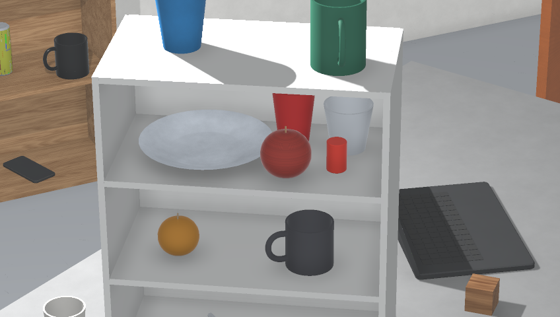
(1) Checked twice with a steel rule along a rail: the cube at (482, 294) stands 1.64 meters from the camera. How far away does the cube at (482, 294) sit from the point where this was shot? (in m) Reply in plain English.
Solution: 1.64 meters, going by the figure you gave.
